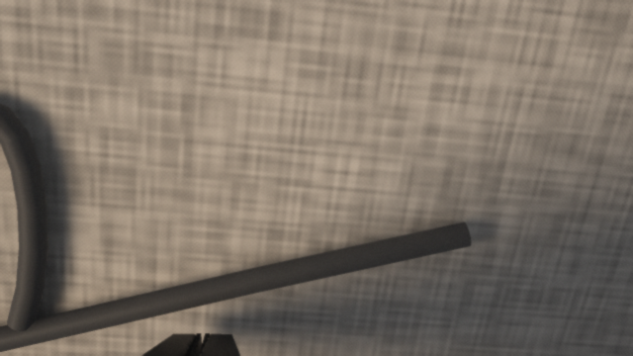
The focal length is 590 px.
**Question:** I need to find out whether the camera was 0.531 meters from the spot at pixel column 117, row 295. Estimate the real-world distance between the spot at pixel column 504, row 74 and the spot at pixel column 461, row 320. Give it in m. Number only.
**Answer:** 0.055

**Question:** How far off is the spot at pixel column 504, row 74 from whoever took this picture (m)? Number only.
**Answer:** 0.113

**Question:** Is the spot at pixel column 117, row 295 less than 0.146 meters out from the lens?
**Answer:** Yes

